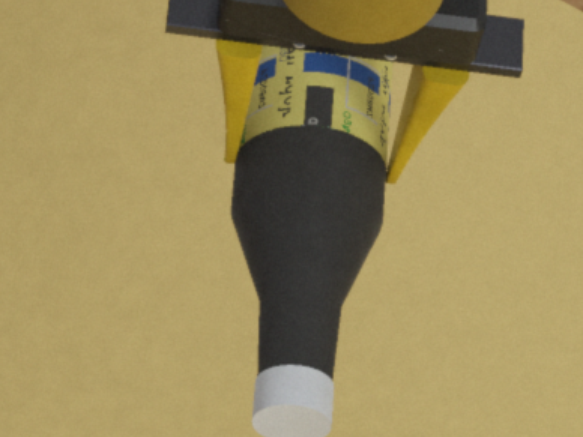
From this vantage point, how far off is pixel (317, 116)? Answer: About 126.4 cm.
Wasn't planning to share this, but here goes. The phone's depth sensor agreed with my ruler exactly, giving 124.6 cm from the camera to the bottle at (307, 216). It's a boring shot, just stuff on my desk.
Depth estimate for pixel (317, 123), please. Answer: About 126.2 cm.
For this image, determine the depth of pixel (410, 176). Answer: About 164.7 cm.
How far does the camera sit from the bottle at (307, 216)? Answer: 124.6 cm.
